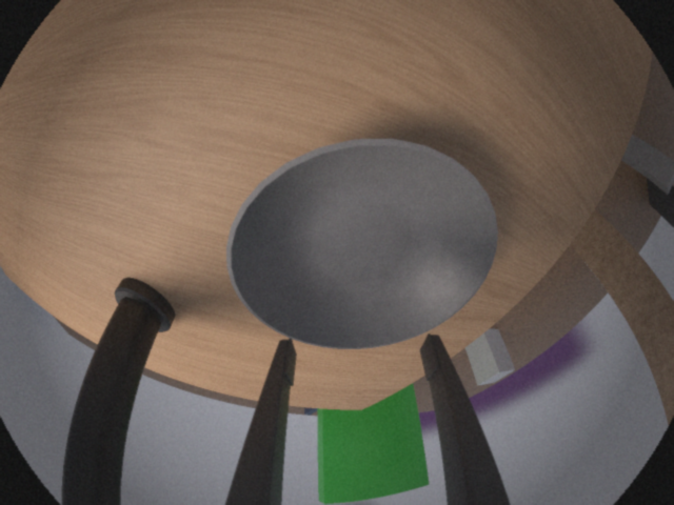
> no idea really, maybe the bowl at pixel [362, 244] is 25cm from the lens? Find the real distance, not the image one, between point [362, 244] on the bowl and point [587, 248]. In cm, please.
179.3 centimetres
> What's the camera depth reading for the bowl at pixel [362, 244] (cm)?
17.5 centimetres
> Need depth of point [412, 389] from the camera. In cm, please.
176.1 centimetres
